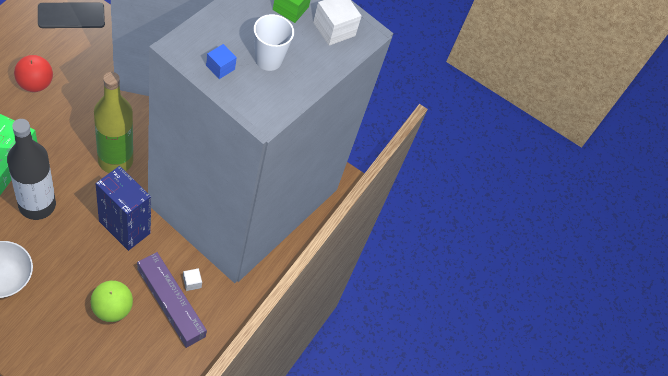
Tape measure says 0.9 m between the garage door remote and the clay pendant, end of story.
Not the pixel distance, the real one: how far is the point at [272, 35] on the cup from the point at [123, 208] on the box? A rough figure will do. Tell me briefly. Straight line: 0.5 m.
